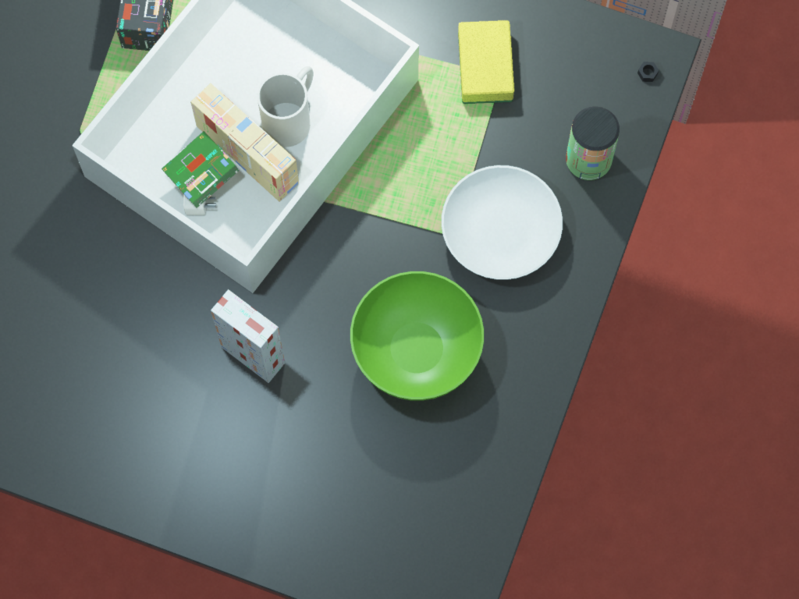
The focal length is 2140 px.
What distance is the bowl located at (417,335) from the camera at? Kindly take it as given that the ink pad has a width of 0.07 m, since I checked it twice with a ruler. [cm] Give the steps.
Actual span ≈ 18.2 cm
Edge pixels: (350, 336), (483, 336)
Apparent span = 483 - 350 = 133 px
Depth = focal length * actual span / apparent span = 2140 * 18.2 / 133 = 292.8 cm
